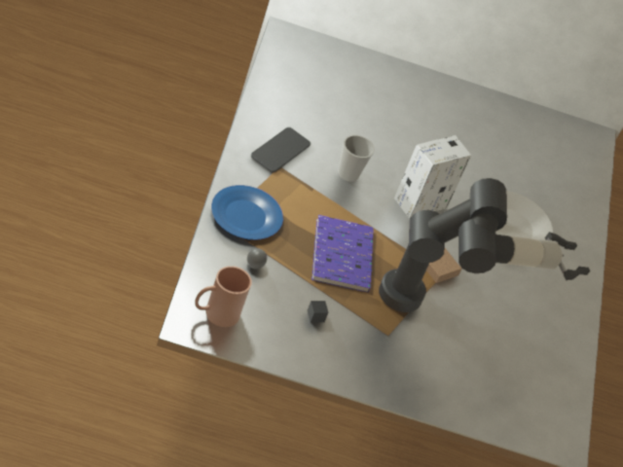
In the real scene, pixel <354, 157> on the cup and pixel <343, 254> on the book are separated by 0.8 feet, point to point.
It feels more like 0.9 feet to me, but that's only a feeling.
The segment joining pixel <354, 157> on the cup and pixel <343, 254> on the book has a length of 0.8 feet.
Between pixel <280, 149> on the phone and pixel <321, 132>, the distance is 0.4 feet.
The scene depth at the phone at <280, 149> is 12.1 feet.
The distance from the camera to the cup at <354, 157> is 11.9 feet.
